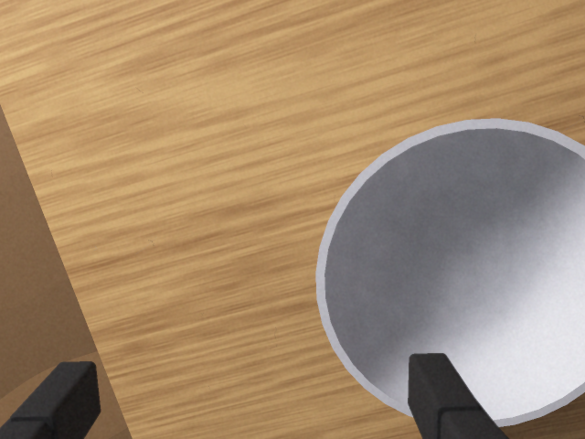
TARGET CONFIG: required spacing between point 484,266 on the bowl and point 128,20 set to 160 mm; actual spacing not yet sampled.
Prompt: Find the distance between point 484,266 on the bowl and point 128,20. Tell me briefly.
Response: ~165 mm

